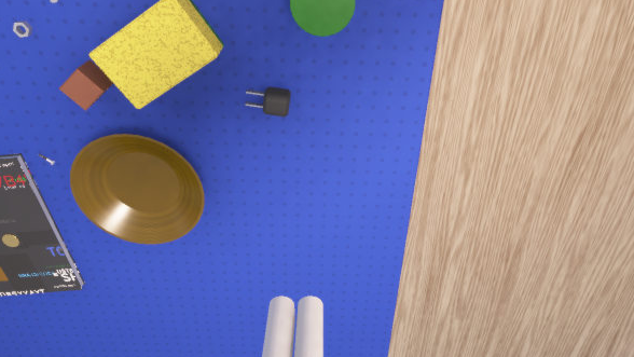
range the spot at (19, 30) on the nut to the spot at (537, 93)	116.2 cm
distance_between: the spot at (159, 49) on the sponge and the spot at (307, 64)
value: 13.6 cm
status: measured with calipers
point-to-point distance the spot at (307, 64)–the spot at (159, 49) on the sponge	13.6 cm
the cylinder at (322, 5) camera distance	37.1 cm
